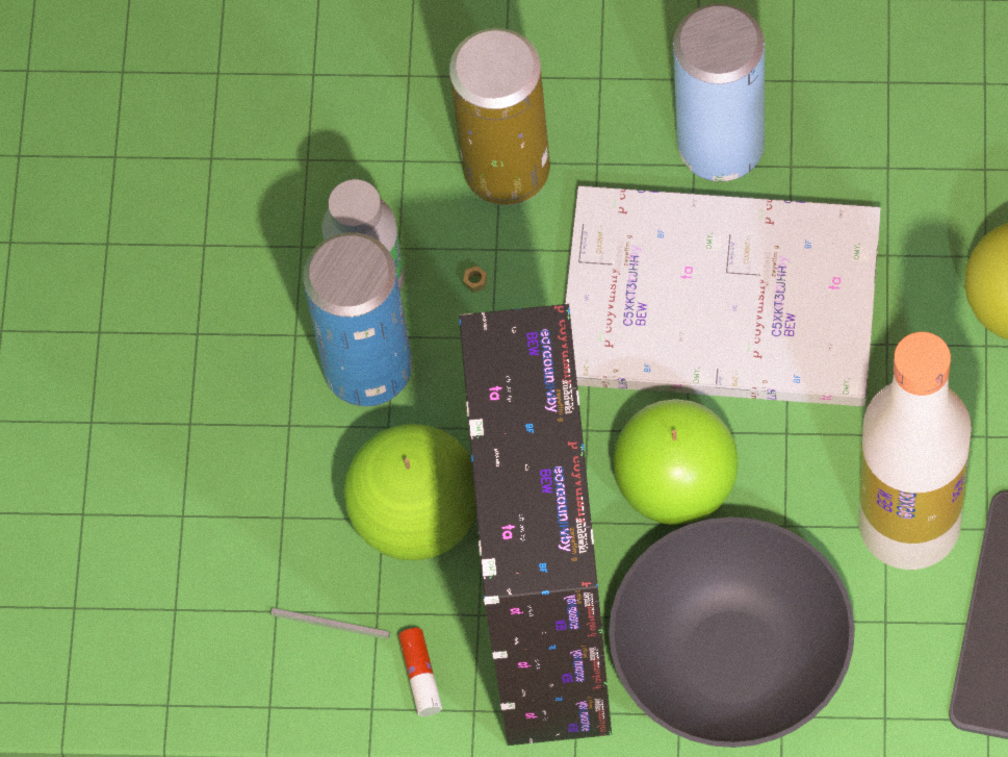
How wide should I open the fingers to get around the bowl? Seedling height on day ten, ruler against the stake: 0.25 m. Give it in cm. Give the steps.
Distance from the camera ≈ 248.9 cm
Edge pixels: (624, 685), (839, 578)
Apparent span = √((839 − 624)² + (685 − 578)²) = 240 px
Focal length ≈ 4370 px
Physical span = distance from the camera × apparent span / focal length = 248.9 × 240 / 4370 = 13.7 cm
